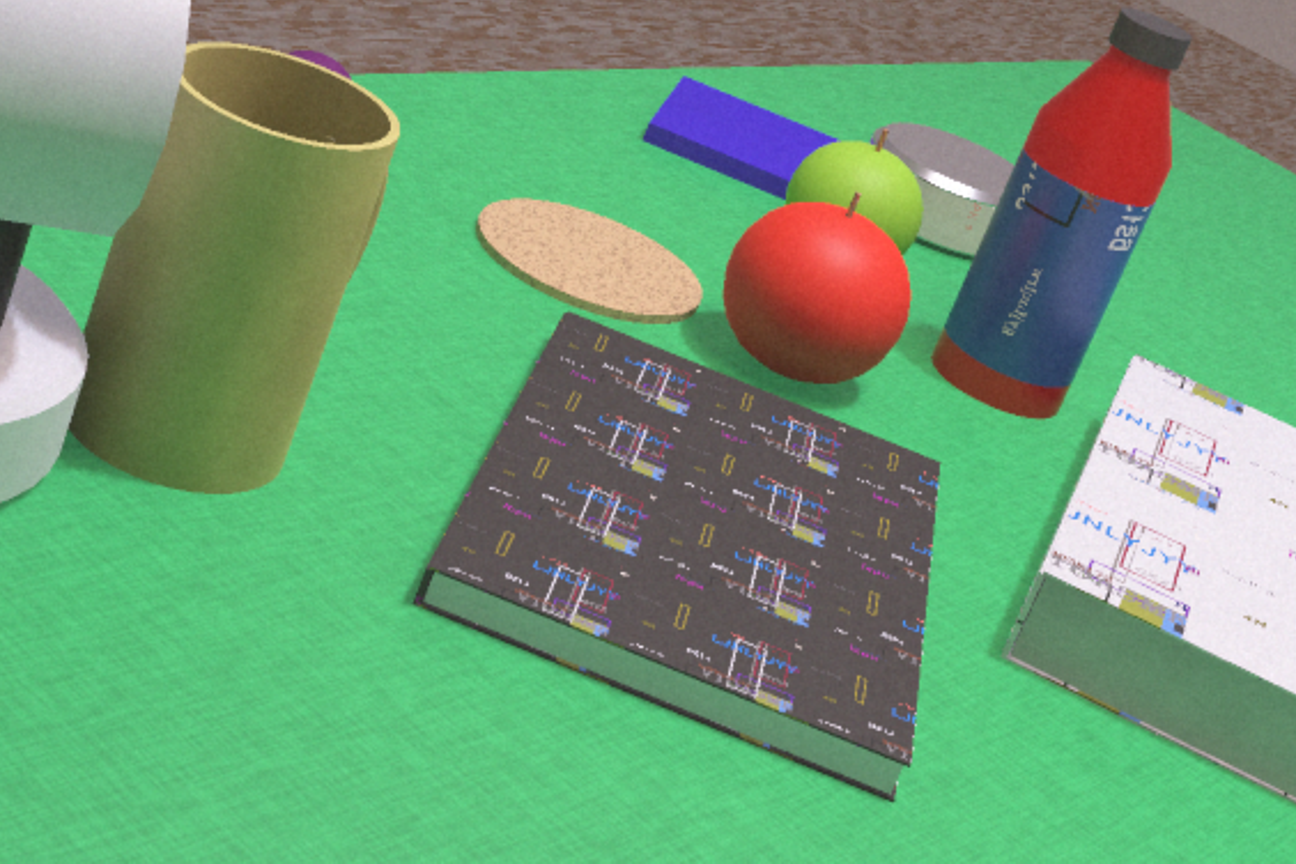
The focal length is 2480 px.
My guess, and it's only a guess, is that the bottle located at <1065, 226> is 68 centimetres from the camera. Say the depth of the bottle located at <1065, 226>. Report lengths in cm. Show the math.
Real size ≈ 17.1 cm
Edge pixels: (984, 403), (1159, 18)
Apparent size = √((1159 − 984)² + (403 − 18)²) = 423 px
Depth = focal length × real size ÷ apparent size = 2480 × 17.1 ÷ 423 = 100.3 cm
